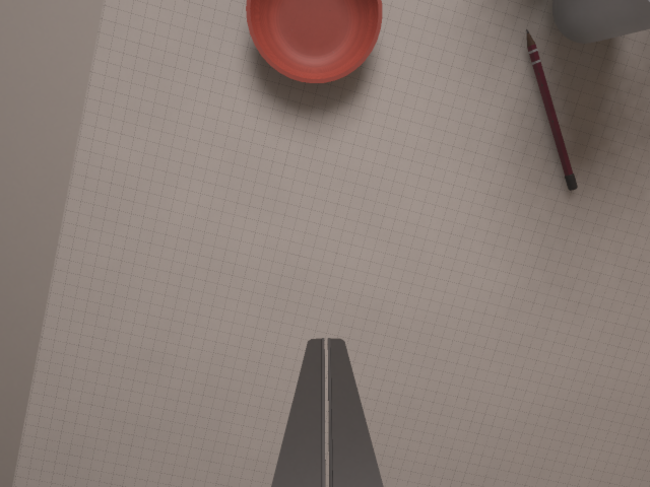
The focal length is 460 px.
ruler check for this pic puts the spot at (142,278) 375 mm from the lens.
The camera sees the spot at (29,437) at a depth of 390 mm.
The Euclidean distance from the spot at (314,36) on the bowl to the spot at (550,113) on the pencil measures 197 mm.
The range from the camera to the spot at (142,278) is 375 mm.
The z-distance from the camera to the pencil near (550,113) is 367 mm.
